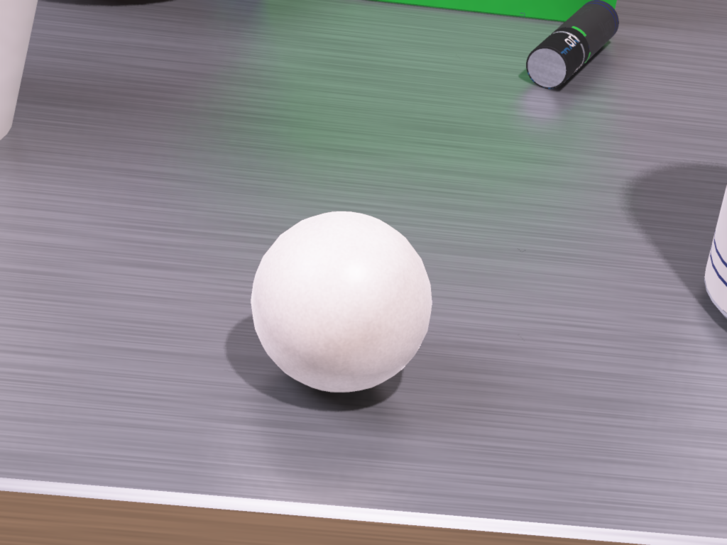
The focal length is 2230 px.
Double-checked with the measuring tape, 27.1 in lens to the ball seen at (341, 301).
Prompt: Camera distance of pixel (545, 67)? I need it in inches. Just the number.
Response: 37.6

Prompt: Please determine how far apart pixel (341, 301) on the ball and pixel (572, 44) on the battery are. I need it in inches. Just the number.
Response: 12.1

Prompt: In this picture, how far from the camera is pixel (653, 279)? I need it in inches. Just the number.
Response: 32.4

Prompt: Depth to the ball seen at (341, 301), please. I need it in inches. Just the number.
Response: 27.1

